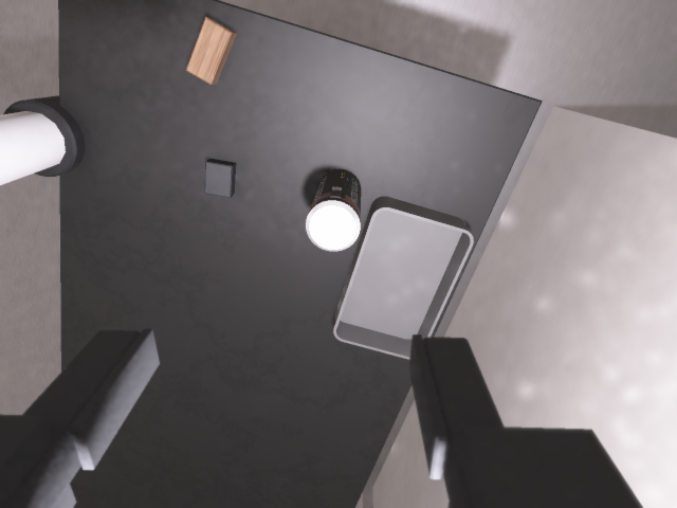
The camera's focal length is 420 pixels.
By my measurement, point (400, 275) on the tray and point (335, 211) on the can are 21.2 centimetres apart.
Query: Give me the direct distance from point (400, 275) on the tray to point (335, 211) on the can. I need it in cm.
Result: 21.2 centimetres
